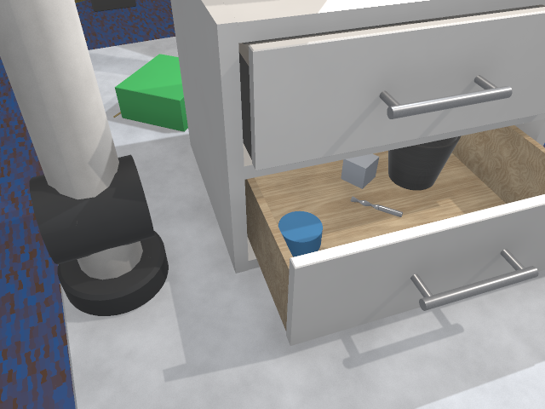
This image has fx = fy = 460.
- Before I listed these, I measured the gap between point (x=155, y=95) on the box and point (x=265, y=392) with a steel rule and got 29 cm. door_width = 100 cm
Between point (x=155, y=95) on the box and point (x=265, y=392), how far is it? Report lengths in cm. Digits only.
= 29
